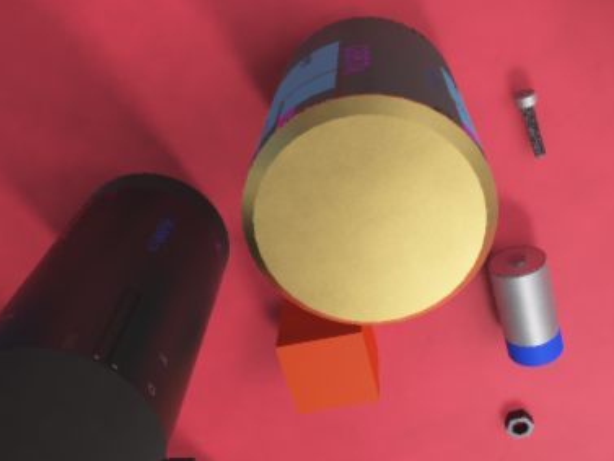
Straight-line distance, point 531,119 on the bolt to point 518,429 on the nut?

It's about 6.7 inches.

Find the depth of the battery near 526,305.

I'd estimate 12.5 inches.

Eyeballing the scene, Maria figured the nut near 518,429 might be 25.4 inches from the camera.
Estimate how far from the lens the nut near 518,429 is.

14.9 inches.

